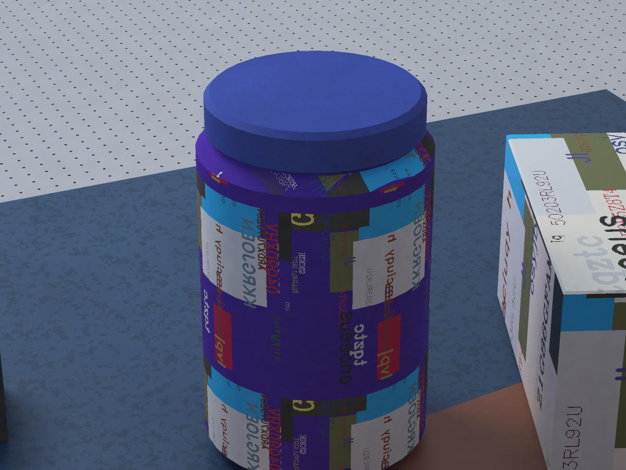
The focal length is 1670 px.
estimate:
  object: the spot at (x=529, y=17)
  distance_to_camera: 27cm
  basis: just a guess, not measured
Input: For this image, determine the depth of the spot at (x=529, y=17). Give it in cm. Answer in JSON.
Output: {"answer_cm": 333.3}
